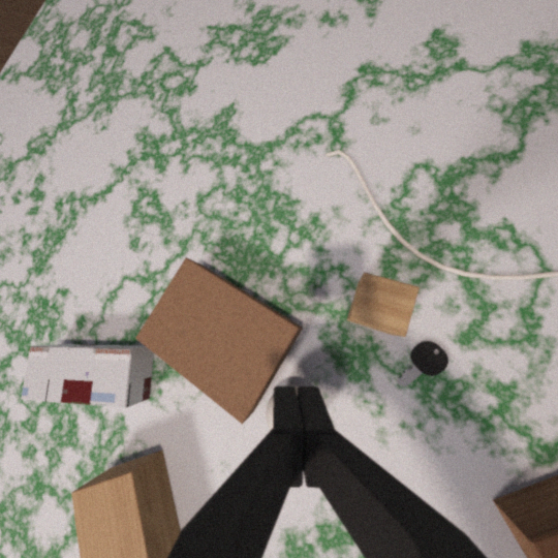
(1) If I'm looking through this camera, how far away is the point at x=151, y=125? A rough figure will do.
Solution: About 30 centimeters from the camera.
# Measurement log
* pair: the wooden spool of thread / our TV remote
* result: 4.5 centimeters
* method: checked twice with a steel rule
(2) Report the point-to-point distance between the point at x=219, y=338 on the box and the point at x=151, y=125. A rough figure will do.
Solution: Looks like 27 centimeters.
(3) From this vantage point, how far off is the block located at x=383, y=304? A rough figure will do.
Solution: Roughly 17 centimeters from the viewpoint.
